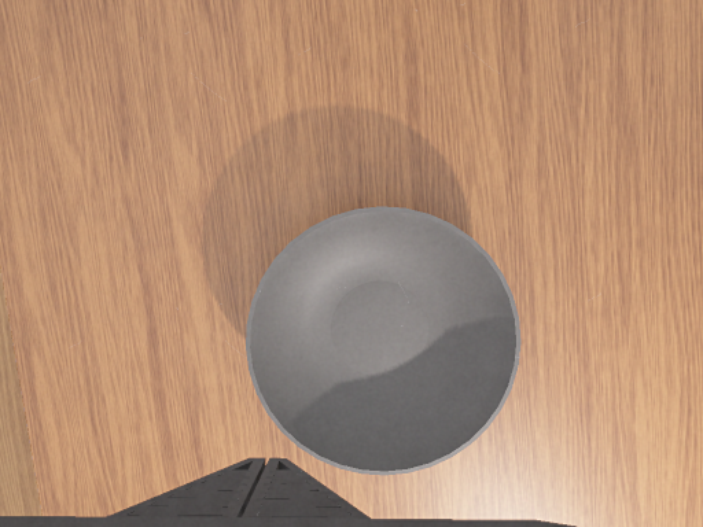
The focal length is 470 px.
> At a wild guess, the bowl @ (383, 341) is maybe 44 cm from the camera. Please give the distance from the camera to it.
roughly 36 cm
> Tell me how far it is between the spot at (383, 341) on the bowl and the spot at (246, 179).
roughly 16 cm
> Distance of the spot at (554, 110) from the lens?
roughly 35 cm
